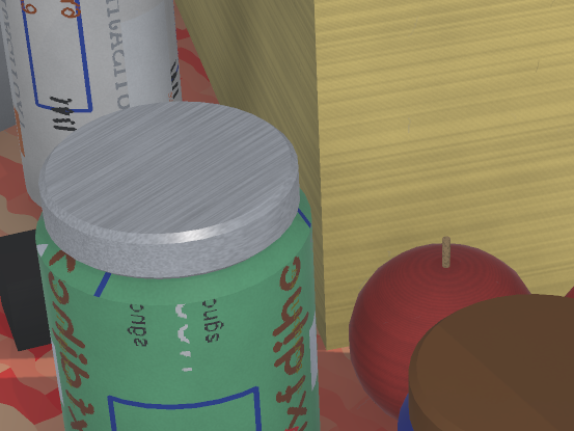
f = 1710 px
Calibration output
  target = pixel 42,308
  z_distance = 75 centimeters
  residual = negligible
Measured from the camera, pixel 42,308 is 75 centimeters away.
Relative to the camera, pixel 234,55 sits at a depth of 86 centimeters.
